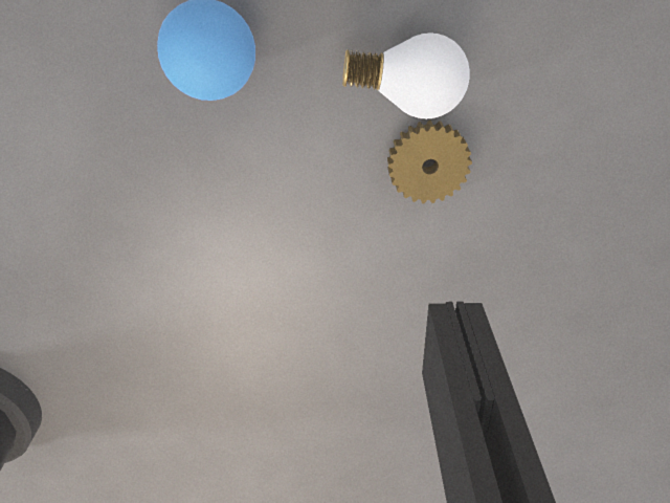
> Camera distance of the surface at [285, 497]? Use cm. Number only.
45.7
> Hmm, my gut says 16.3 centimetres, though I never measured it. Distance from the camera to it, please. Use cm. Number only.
45.7
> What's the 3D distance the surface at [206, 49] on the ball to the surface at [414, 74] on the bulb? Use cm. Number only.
8.8
